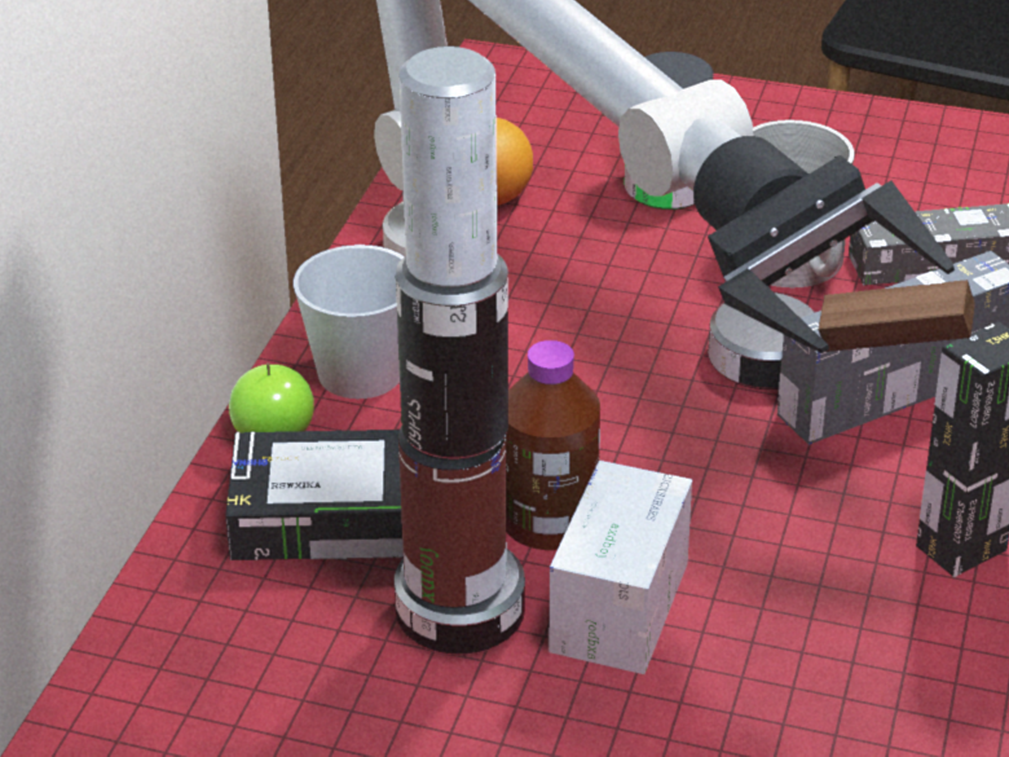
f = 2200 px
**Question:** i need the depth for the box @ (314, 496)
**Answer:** About 1.49 metres.

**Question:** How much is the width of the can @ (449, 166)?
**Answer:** About 0.05 metres.

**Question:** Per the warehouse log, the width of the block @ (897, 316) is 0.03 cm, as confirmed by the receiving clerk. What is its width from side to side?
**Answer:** 0.03 cm can't be right. It looks like about 0.03 metres.

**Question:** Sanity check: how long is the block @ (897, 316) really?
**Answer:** About 0.09 metres.

